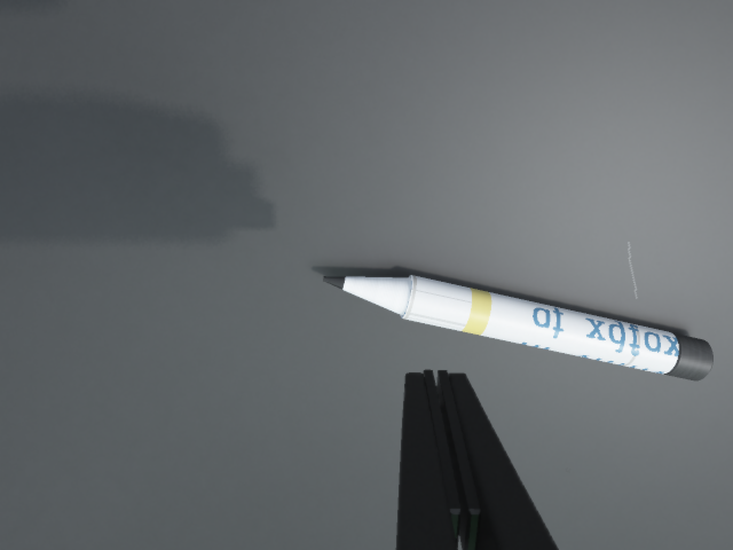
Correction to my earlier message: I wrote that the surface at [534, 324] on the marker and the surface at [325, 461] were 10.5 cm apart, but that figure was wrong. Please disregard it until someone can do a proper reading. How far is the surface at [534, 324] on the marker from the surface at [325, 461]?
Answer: 10.2 cm
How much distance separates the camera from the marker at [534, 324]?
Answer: 19.2 cm
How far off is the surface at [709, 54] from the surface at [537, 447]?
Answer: 15.4 cm
